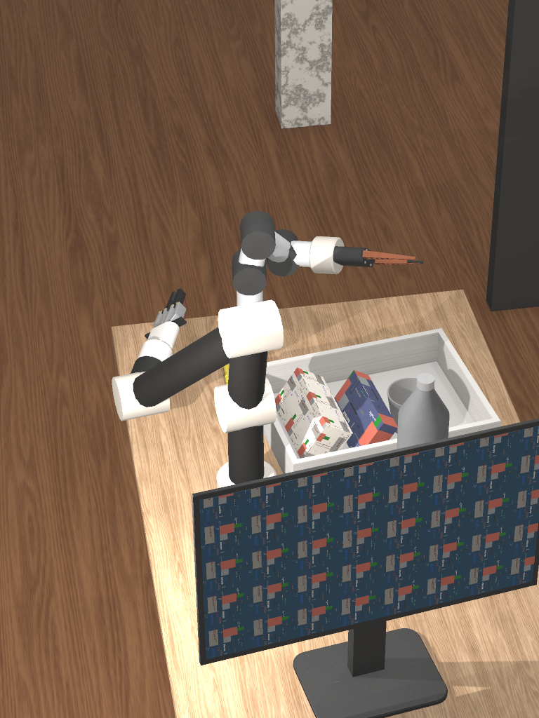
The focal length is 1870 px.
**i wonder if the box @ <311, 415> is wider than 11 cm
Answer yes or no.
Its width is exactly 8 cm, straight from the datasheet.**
no

